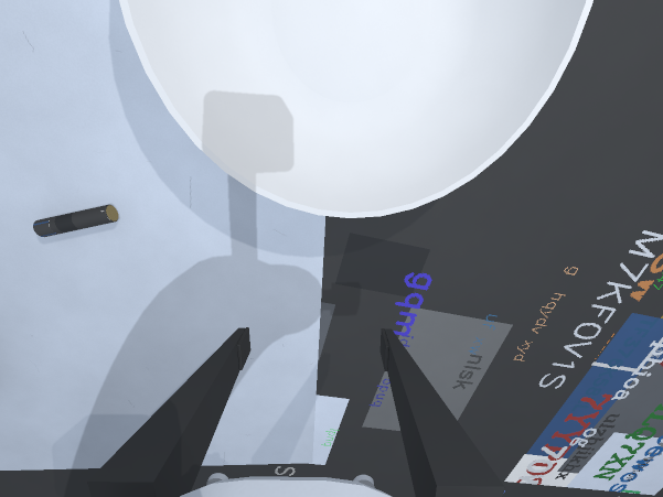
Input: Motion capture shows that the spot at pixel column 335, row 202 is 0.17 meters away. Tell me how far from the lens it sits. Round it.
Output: 0.17 meters
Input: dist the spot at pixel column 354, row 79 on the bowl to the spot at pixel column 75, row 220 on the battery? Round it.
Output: approx. 0.19 meters
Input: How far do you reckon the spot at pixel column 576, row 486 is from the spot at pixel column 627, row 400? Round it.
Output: approx. 0.14 meters
